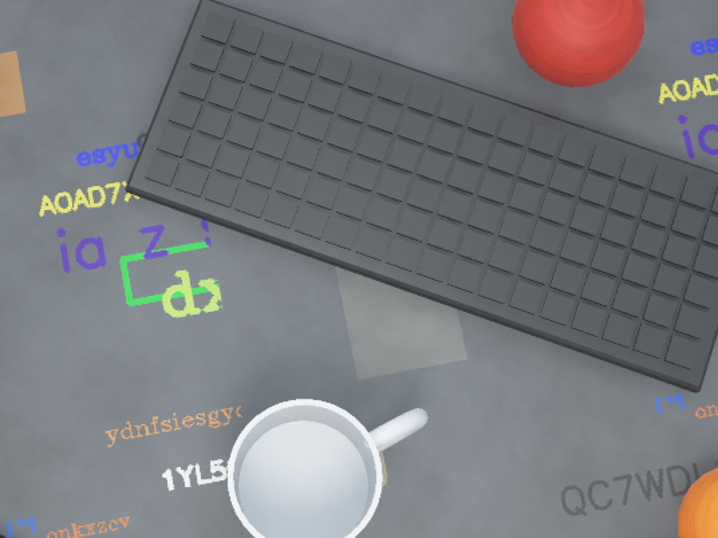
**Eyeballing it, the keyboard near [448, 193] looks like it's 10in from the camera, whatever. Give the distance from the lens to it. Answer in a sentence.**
Its depth is about 35.2in.

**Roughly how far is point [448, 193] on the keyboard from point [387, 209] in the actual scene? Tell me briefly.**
Estimated: 1.5in.

